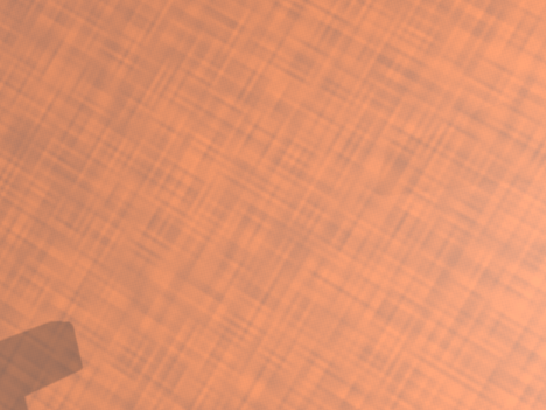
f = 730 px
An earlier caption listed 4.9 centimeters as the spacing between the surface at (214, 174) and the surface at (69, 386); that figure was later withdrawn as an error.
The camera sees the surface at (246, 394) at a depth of 25.8 centimeters.
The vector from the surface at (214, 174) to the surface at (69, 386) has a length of 9.3 centimeters.
